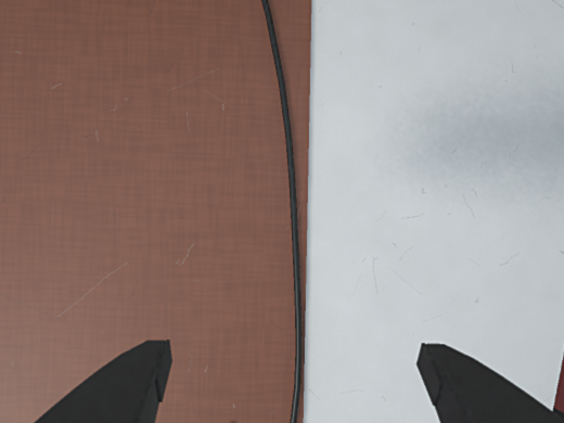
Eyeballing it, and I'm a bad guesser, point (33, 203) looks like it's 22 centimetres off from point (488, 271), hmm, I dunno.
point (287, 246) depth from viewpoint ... 27 centimetres.
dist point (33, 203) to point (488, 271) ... 29 centimetres.
